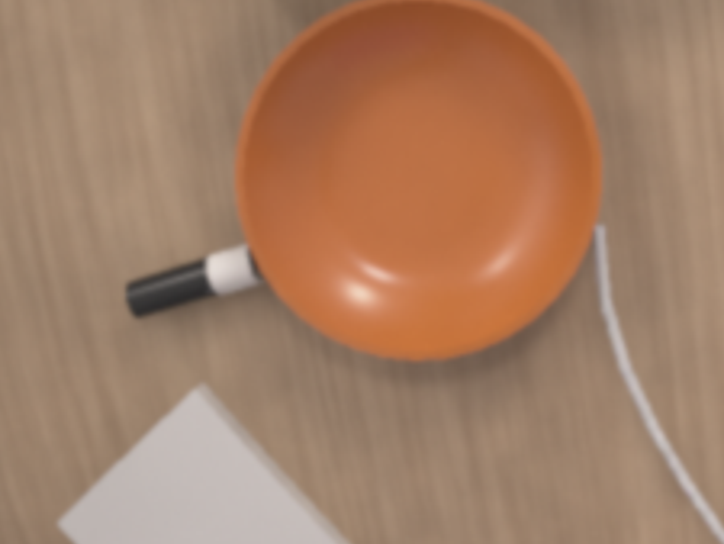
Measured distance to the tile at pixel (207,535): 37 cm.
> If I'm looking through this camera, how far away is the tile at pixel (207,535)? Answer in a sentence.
It's 37 cm away.
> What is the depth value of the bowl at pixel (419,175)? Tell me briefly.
33.3 cm from the camera.
